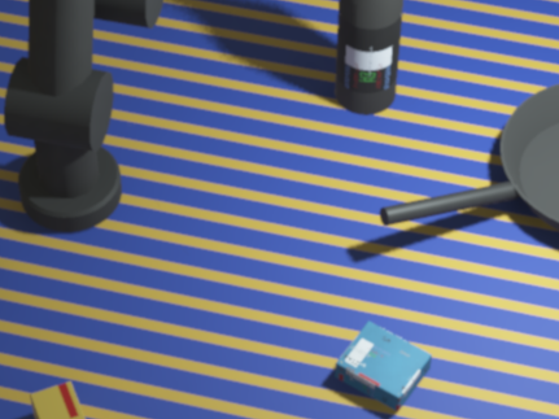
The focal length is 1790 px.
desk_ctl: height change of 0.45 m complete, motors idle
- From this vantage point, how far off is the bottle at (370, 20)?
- around 2.08 m
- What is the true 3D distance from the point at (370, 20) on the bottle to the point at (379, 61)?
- around 0.07 m
